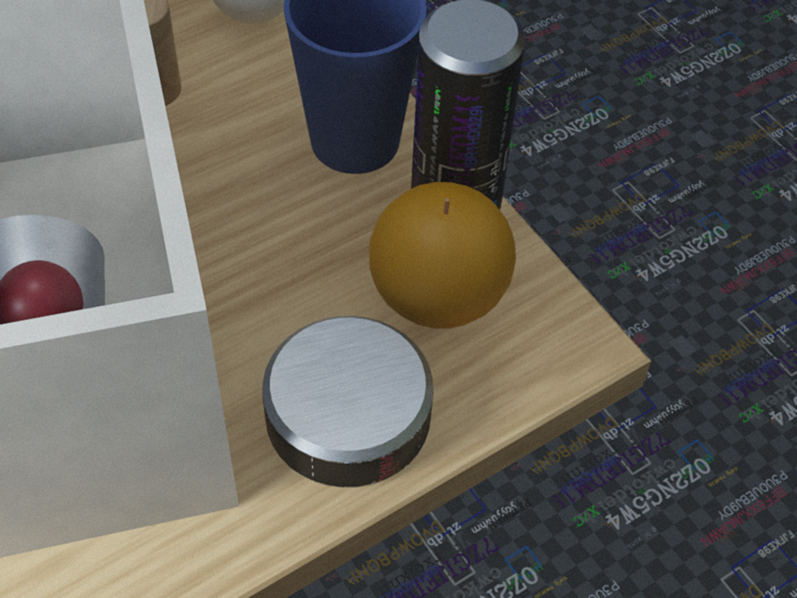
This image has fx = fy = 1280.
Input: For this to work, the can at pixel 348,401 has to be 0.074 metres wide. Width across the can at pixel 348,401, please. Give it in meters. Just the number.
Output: 0.083
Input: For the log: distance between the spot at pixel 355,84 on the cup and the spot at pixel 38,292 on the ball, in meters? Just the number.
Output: 0.212
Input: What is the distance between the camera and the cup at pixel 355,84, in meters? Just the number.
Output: 0.685
